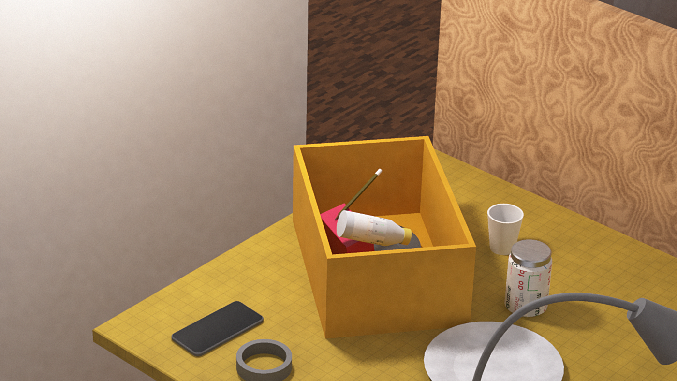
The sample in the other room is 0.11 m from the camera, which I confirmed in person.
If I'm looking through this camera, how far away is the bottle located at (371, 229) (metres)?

3.03

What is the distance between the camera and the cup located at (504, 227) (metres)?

3.17

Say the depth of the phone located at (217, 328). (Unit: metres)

2.99

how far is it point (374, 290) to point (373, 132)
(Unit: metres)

2.15

